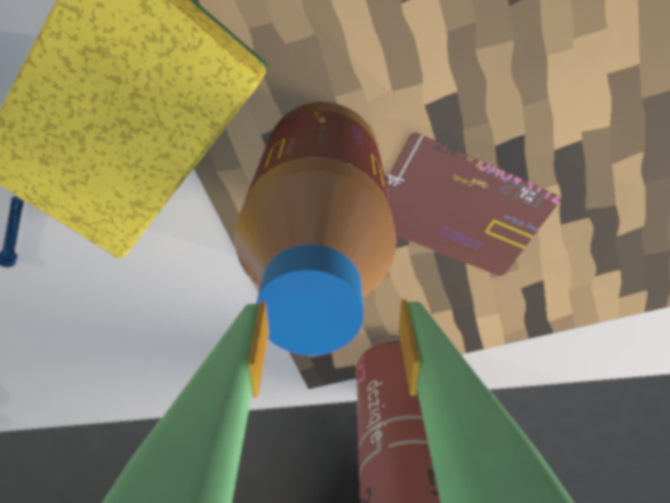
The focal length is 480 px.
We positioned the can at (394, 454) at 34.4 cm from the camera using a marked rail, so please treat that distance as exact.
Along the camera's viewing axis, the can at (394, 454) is 34.4 cm out.
